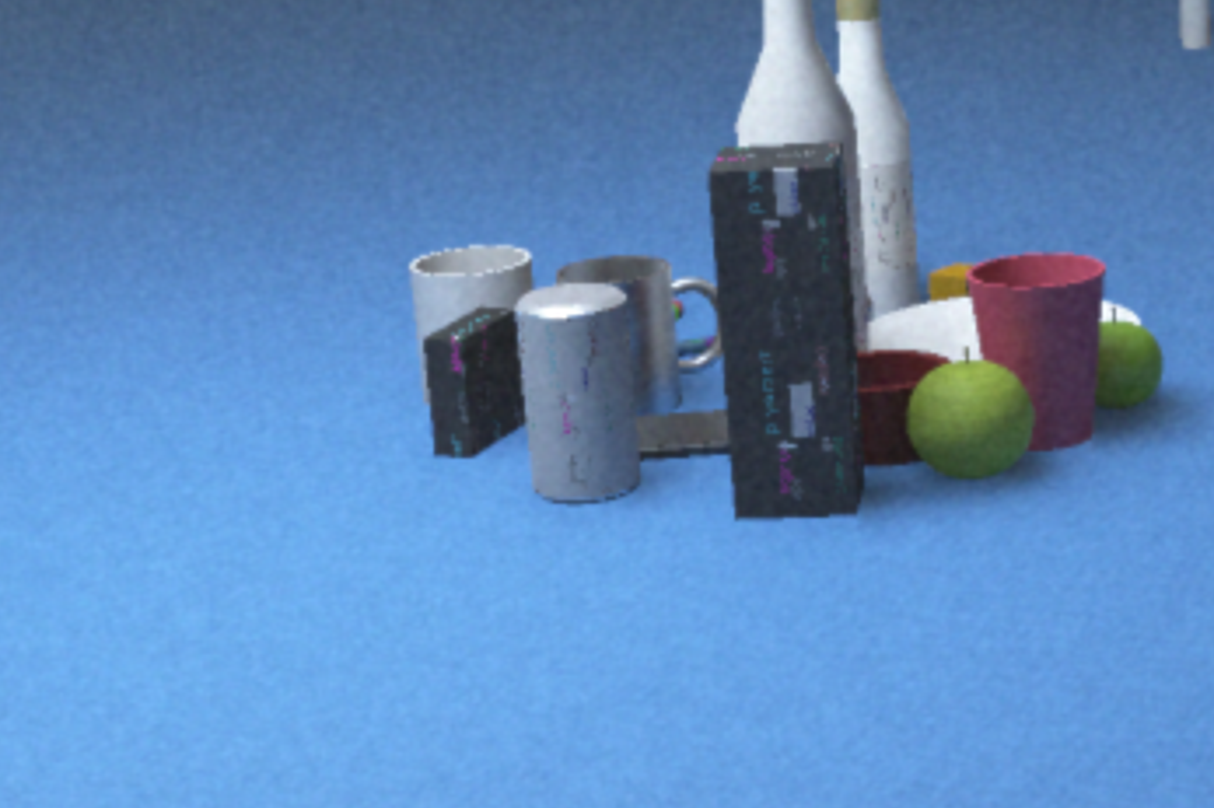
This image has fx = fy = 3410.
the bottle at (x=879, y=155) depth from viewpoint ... 7.7 ft
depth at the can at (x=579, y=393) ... 6.6 ft
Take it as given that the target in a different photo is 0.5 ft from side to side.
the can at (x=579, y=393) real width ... 0.2 ft
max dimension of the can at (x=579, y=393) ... 0.4 ft
